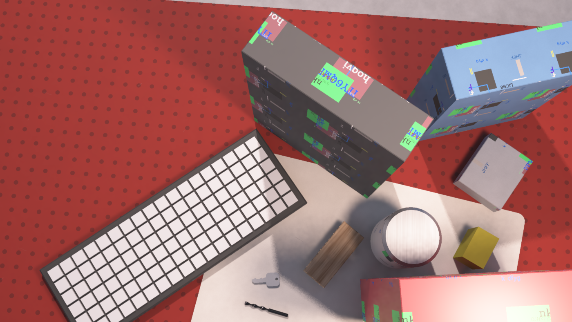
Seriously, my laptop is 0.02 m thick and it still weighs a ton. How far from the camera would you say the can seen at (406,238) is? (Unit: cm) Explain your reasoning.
Physical size ≈ 7.3 cm
Edges: (402, 208), (408, 267)
Apparent size = sqrt((408 - 402)^2 + (267 - 208)^2) = 59 px
Focal length ≈ 600 px
Depth = focal length * physical size / apparent size = 600 * 7.3 / 59 = 74.2 cm
